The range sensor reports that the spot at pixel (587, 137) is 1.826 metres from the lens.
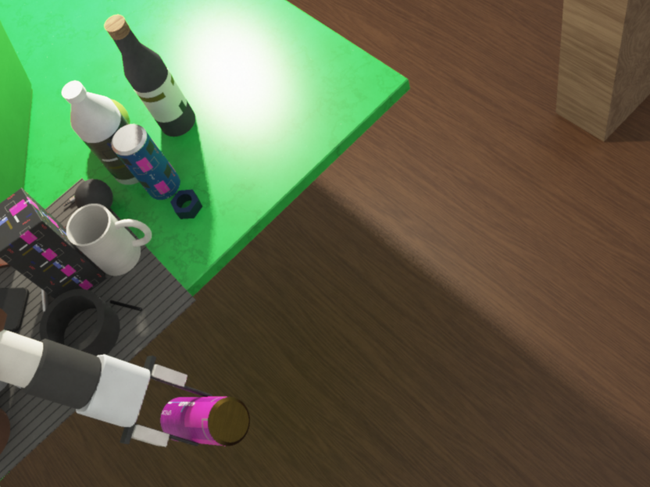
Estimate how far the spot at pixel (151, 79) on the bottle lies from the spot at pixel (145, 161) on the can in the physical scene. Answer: 0.112 metres.
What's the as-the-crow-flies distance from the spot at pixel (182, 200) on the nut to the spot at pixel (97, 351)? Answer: 0.233 metres.
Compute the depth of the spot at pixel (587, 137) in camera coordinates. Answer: 1.826 metres.
